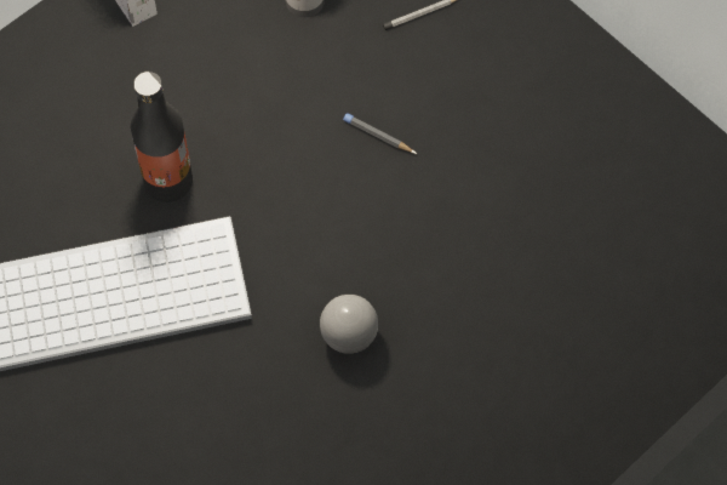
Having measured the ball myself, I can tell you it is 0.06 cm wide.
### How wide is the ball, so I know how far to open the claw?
It looks closer to 0.06 meters, so I'd double-check that 0.06 cm.

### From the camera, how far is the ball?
1.99 meters

